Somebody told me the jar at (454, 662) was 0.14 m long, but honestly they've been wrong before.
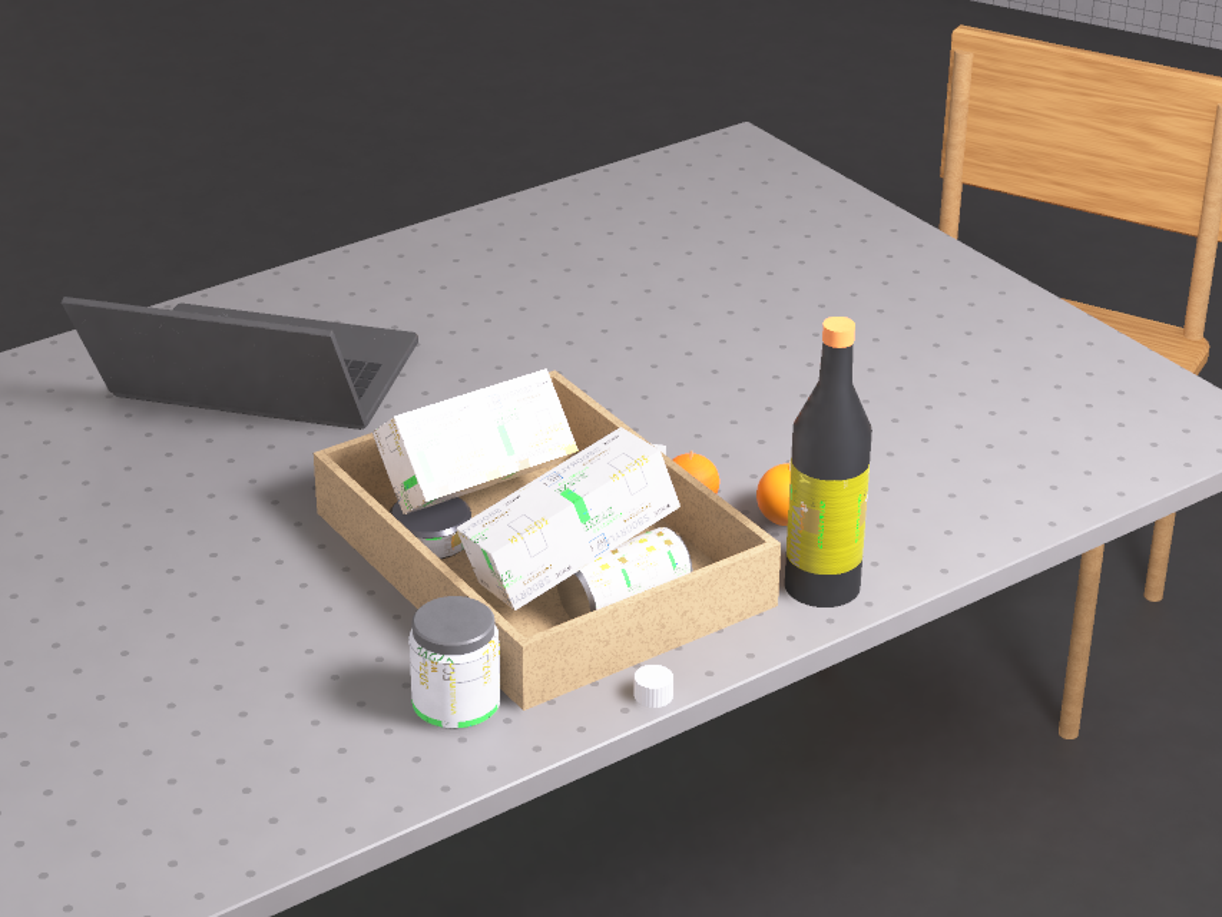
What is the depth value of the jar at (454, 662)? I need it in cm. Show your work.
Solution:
Real size ≈ 12.1 cm
Opposite edges: (454, 596), (454, 728)
Size in pixels = 728 - 596 = 132 px
Focal length ≈ 2500 px
Depth = focal length · real size / size in pixels = 2500 · 12.1 / 132 = 229.2 cm
